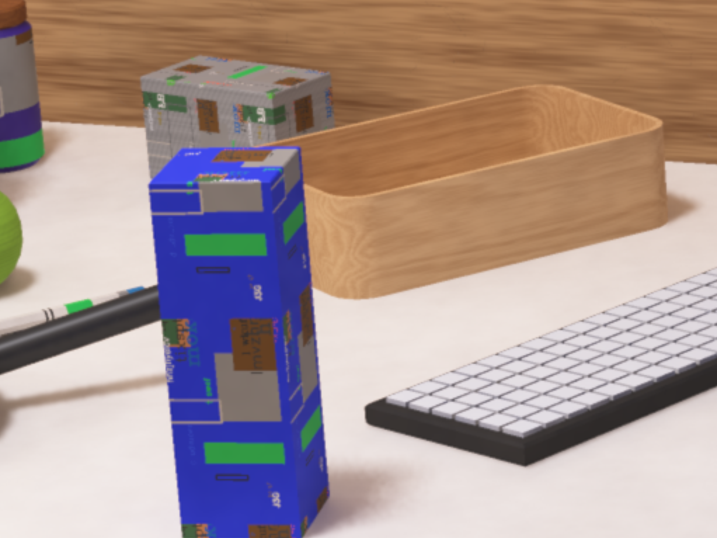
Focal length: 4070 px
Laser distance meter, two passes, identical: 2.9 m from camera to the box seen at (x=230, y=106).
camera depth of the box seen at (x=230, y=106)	2.9 m
